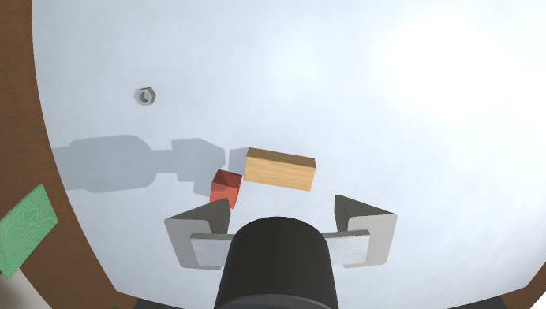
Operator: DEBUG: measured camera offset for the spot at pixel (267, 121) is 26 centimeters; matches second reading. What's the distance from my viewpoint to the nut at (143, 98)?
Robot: 25 centimeters
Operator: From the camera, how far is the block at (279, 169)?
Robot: 26 centimeters
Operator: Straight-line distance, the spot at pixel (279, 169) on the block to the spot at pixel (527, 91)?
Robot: 33 centimeters
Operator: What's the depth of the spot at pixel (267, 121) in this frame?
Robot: 26 centimeters
